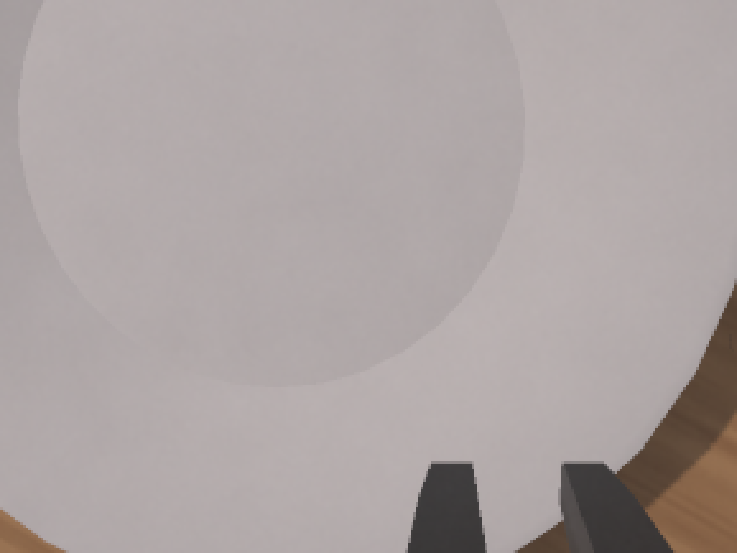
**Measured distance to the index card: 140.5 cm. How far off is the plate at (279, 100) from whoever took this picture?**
That's 23.5 cm.

